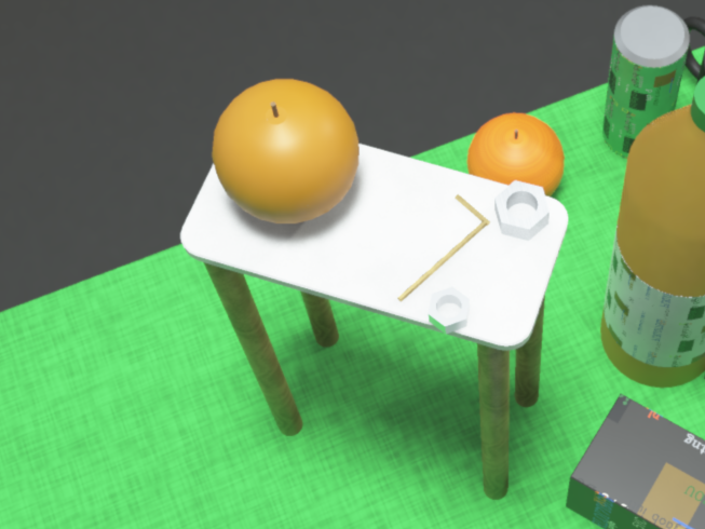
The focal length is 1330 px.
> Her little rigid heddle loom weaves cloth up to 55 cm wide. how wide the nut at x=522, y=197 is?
3 cm.
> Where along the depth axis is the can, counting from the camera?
93 cm.
